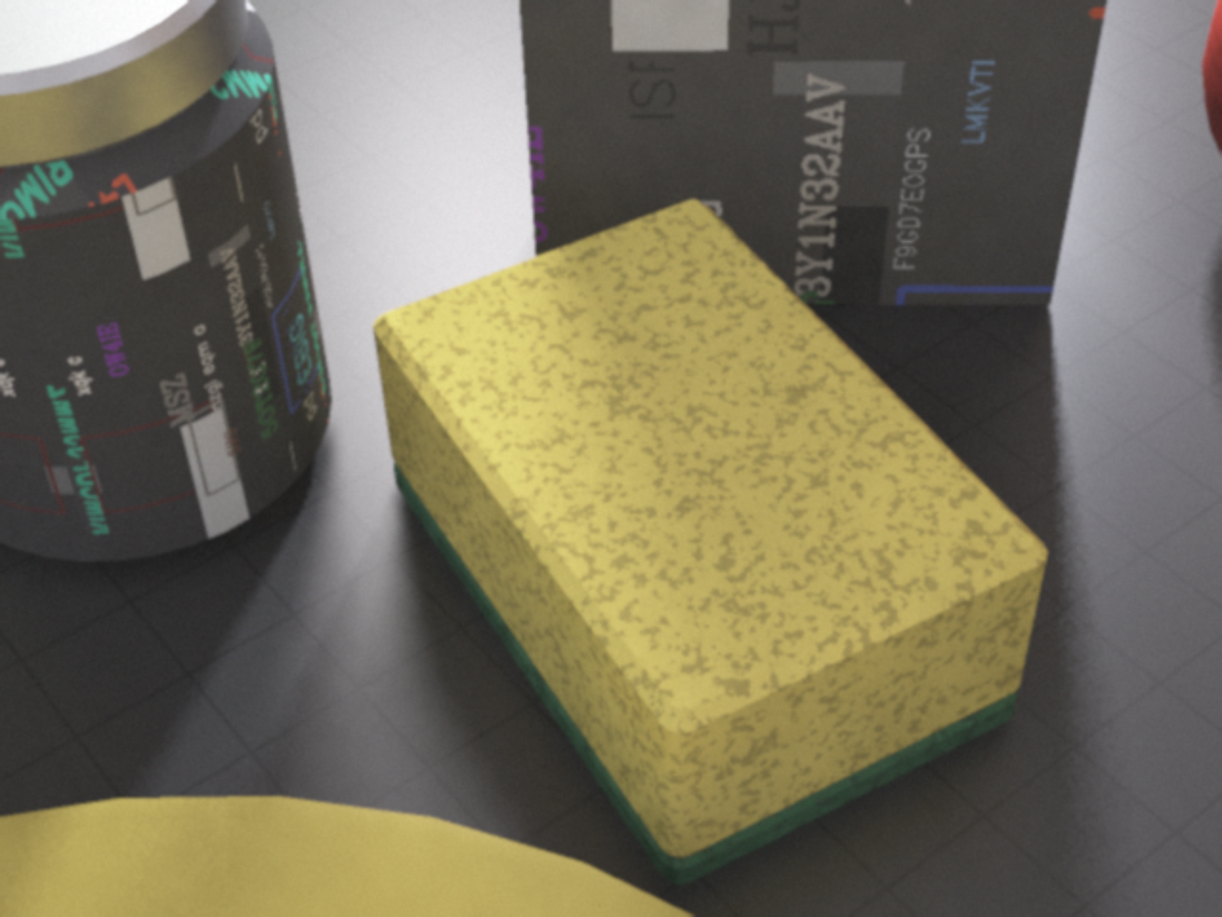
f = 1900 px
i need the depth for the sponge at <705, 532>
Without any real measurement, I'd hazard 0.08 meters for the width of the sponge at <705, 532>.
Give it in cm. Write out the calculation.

Real size ≈ 7.1 cm
Opposite edges: (507, 645), (887, 386)
Apparent size = √((887 − 507)² + (645 − 386)²) = 460 px
Distance = focal length × real size / apparent size = 1900 × 7.1 / 460 = 29.3 cm
